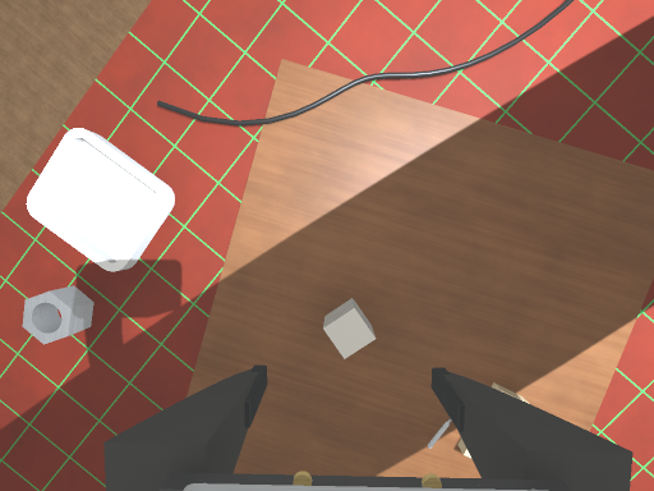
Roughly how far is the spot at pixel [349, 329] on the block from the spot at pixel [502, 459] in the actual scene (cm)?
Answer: Roughly 12 centimetres.
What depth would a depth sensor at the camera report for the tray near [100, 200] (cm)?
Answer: Roughly 23 centimetres.
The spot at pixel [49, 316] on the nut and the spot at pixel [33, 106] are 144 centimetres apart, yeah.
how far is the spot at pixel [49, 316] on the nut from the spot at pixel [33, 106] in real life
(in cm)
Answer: 144 centimetres.
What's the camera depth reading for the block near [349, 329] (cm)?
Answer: Roughly 20 centimetres.
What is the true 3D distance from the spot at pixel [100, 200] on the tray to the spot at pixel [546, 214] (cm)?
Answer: Roughly 36 centimetres.
